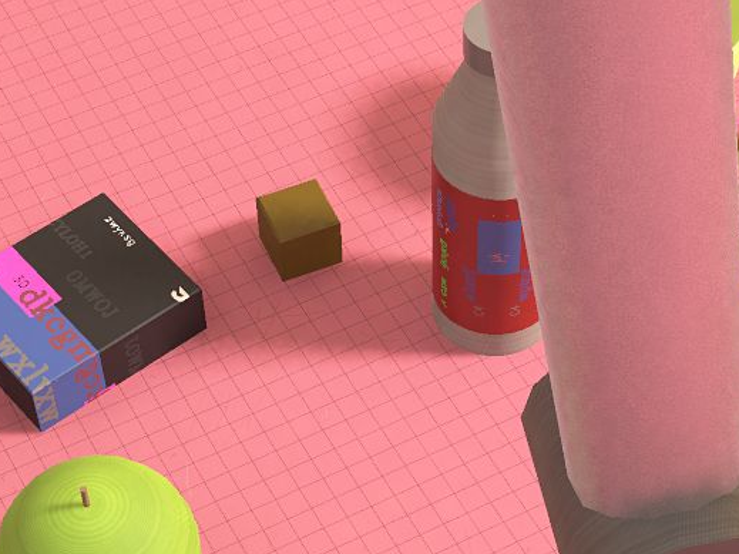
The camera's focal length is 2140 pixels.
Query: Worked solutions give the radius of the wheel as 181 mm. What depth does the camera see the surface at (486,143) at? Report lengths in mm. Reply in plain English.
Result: The depth is 813 mm.
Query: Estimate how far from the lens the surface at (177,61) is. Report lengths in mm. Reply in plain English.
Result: Maybe 1024 mm.
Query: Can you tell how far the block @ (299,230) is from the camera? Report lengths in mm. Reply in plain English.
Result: About 917 mm from the camera.
